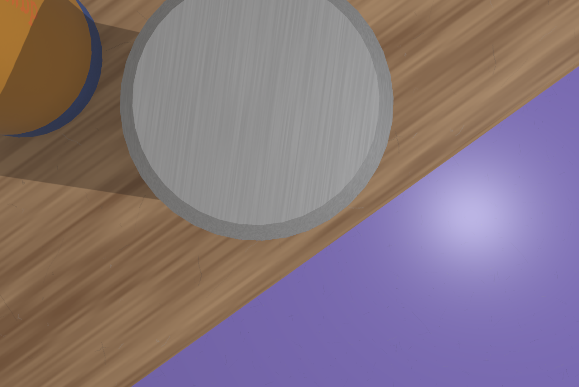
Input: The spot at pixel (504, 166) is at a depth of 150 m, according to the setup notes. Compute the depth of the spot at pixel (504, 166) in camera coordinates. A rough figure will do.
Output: About 1.17 m, going by the photo. Is 150 m a typo?
